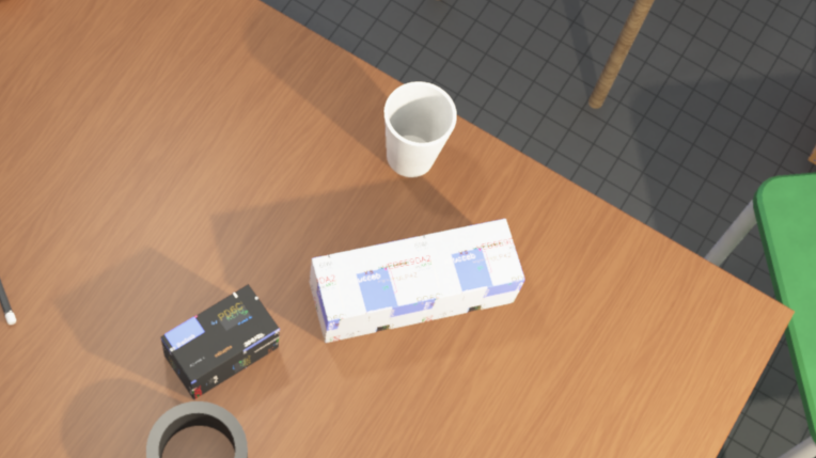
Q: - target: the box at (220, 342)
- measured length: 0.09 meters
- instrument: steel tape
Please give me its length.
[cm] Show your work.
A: Real span = 9.0 cm (as stated)
No estimate is needed, so the answer is 9.0 cm.
